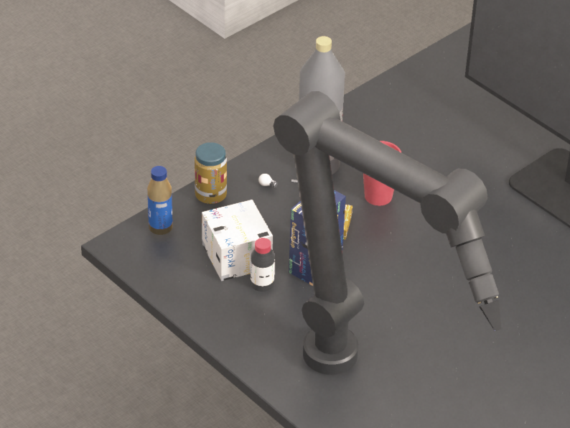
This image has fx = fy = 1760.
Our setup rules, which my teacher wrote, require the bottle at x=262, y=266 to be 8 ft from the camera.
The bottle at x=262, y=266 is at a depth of 11 ft.
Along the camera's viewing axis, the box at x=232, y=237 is 11 ft out.
